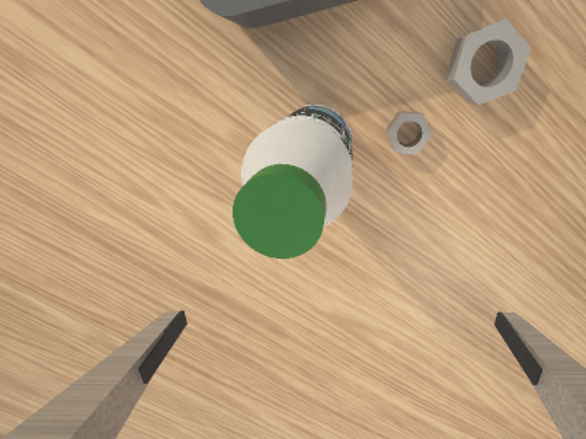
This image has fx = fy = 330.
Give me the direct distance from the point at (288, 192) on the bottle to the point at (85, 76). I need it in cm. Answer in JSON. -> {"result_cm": 21.5}
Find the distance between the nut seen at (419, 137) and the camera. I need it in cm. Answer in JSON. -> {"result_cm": 22}
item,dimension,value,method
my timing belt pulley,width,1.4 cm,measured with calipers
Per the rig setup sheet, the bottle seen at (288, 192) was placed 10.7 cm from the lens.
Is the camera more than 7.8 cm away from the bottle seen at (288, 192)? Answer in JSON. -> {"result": true}
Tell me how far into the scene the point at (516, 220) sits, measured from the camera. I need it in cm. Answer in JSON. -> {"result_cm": 23.7}
